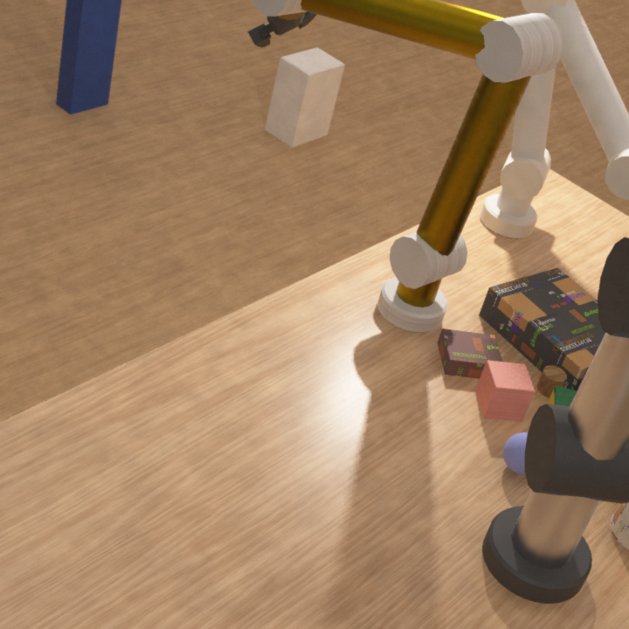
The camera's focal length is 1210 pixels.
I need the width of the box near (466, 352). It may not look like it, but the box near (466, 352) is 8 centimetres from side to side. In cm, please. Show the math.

True span = 8.0 cm, as given
There's nothing to calculate: the width is 8.0 cm.
